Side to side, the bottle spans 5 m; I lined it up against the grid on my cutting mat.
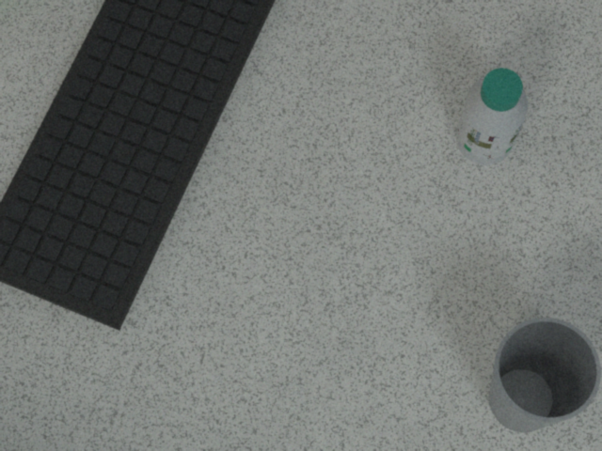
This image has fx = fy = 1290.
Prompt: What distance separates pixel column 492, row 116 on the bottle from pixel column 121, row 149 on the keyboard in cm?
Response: 30 centimeters

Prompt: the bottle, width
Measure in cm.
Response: I think there's been a mix-up: it looks like 5 centimeters, not 5 m.

